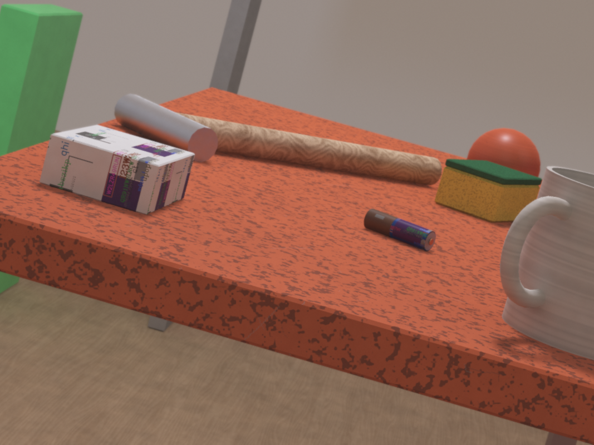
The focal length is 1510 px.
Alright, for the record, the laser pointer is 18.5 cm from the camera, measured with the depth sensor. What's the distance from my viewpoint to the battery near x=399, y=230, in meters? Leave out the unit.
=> 1.01
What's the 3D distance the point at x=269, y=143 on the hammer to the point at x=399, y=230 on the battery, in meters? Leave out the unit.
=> 0.235
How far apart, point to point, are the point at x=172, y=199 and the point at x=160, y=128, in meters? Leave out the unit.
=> 0.229
